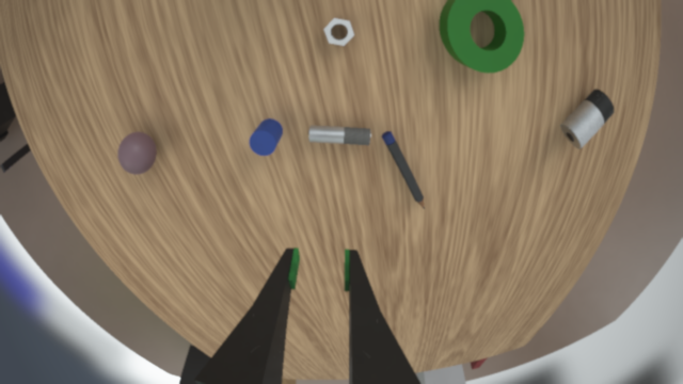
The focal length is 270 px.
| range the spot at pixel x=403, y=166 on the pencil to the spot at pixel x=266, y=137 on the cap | 121 millimetres |
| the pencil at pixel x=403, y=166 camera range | 232 millimetres |
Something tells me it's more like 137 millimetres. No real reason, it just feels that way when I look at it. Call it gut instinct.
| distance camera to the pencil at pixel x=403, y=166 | 232 millimetres |
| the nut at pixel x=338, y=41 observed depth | 170 millimetres |
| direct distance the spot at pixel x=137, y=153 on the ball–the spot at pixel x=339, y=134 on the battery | 189 millimetres |
